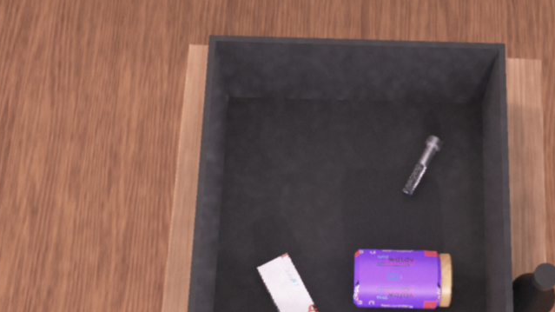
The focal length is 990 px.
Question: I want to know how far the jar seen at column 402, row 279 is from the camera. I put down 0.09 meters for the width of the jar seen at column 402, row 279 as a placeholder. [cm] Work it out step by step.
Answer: True size ≈ 7.7 cm
Opposite edges: (402, 308), (403, 250)
Size in the image = √((403 - 402)² + (308 - 250)²) = 58 px
Distance from the camera = focal length × true size / size in the image = 990 × 7.7 / 58 = 131.4 cm
